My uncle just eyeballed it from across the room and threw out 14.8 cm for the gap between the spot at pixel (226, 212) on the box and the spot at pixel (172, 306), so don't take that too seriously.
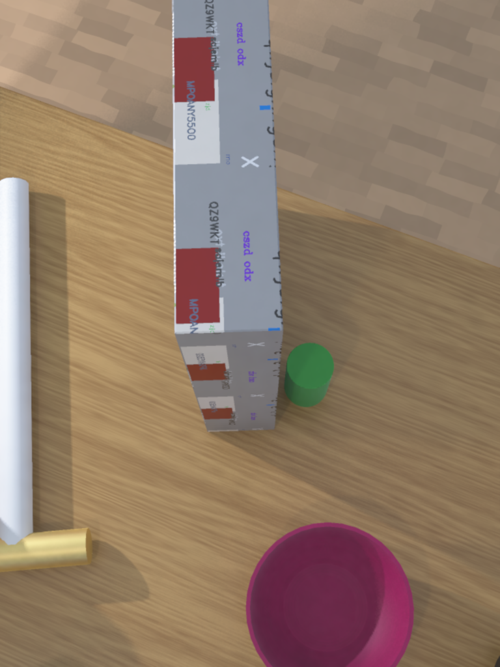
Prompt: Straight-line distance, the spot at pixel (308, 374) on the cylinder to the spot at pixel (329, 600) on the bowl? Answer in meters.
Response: about 0.173 metres

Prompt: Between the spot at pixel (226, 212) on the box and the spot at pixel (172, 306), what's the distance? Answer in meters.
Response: about 0.286 metres

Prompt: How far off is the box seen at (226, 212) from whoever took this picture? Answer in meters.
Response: about 0.445 metres

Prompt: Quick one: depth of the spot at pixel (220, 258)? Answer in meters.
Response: about 0.438 metres

